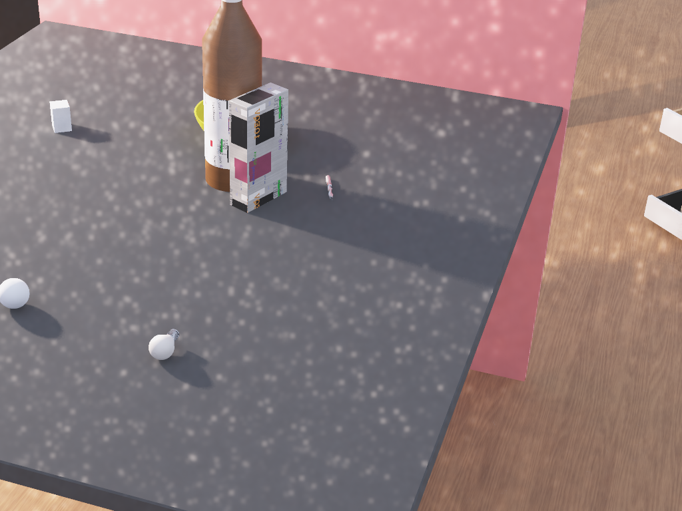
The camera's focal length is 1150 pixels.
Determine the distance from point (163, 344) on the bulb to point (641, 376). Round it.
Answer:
~137 centimetres
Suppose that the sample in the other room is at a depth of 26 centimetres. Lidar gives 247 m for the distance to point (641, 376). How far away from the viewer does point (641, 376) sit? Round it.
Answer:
About 247 centimetres, going by the photo. Is 247 m a typo?
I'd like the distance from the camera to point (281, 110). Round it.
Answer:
~170 centimetres
